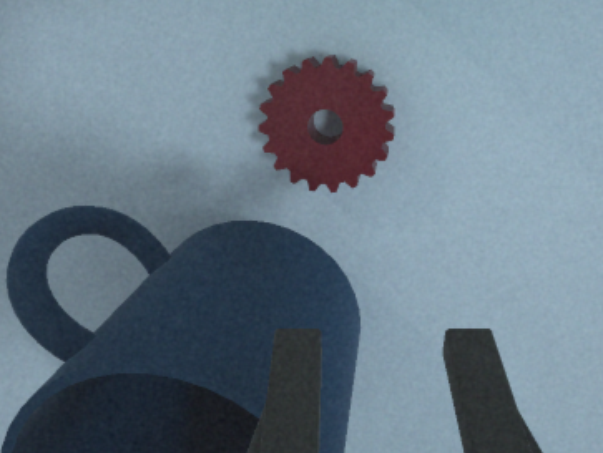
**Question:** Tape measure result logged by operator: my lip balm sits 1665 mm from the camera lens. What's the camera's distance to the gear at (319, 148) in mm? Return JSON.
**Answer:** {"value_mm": 190}

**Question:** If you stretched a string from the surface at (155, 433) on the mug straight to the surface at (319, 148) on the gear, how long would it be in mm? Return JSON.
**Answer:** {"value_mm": 125}

